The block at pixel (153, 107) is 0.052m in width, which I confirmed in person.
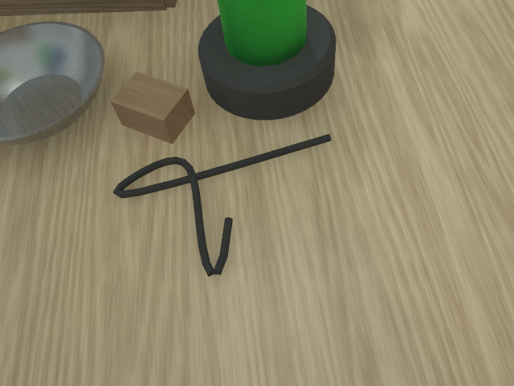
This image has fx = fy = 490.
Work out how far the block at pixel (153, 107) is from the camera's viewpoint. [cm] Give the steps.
Real size: about 5.2 cm (from the question)
Opposite edges: (118, 93), (189, 120)
Apparent size = sqrt((189 - 118)^2 + (120 - 93)^2) = 76 px
Distance = focal length * real size / apparent size = 490 * 5.2 / 76 = 33.5 cm
